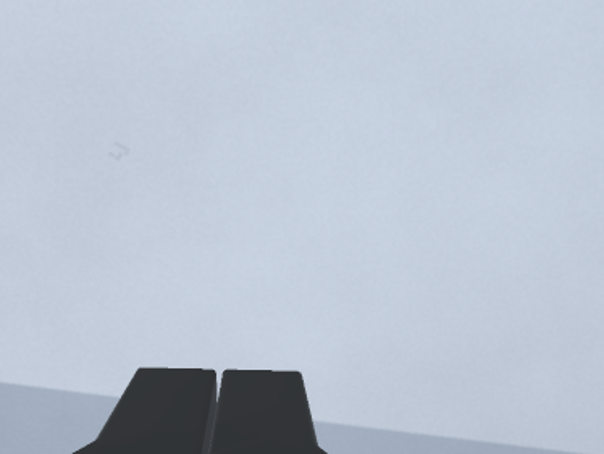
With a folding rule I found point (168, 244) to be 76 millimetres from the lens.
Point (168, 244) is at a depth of 76 millimetres.
